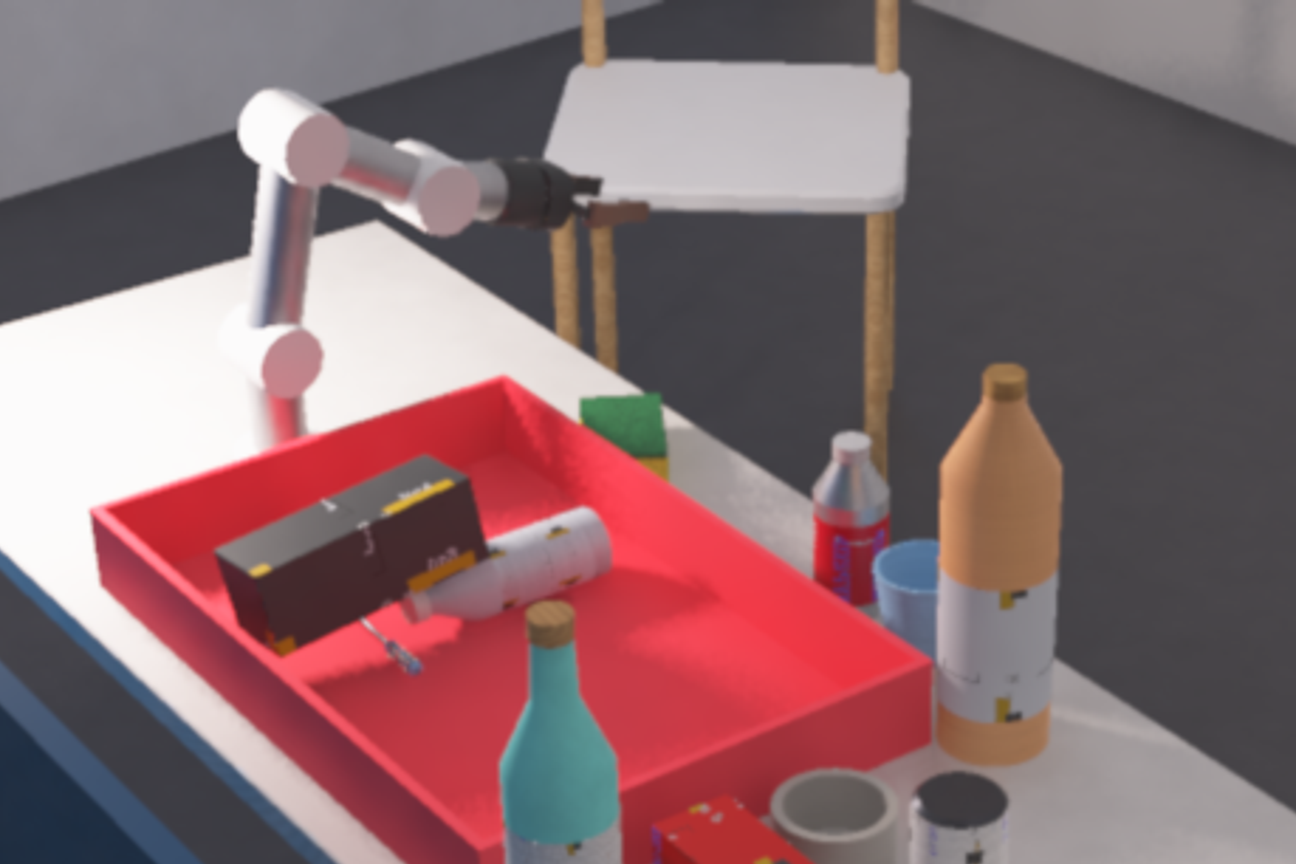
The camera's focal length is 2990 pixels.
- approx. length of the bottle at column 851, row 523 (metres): 0.14
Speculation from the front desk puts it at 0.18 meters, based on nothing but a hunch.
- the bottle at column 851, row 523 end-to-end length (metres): 0.14
